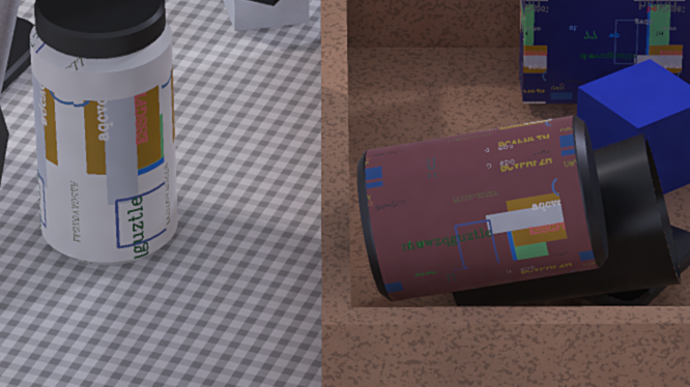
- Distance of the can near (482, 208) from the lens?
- 1.59m
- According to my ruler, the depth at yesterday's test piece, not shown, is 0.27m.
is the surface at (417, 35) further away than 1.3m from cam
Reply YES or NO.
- YES
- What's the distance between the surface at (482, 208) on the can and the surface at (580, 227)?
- 0.05m
